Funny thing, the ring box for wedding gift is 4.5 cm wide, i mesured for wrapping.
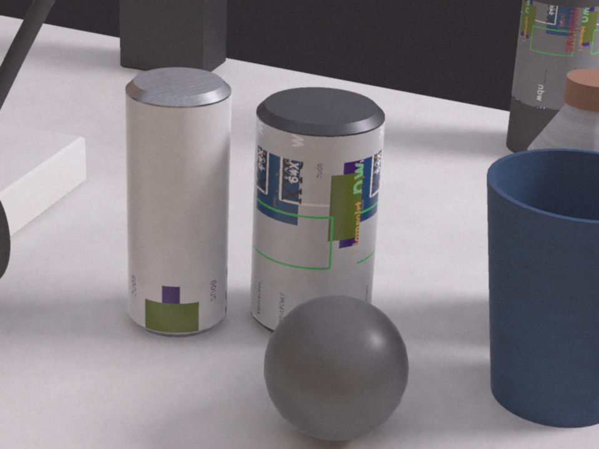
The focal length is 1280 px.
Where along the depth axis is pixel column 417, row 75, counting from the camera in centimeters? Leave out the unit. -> 141.5
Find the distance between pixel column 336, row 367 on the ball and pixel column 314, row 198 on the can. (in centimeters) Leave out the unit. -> 11.2
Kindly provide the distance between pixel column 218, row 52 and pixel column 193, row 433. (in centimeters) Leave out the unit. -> 55.6
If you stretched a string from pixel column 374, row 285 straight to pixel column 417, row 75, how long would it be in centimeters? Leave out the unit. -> 70.7
